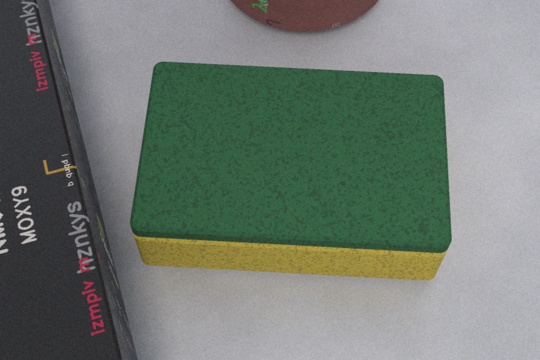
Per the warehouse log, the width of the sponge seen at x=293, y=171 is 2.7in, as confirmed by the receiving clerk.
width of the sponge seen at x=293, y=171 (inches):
2.7
